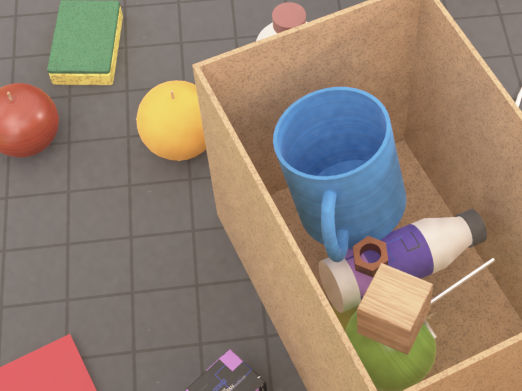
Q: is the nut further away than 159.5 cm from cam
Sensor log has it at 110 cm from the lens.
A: no
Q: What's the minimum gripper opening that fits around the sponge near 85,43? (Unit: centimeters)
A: 9.1
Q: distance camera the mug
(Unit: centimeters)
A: 116.9
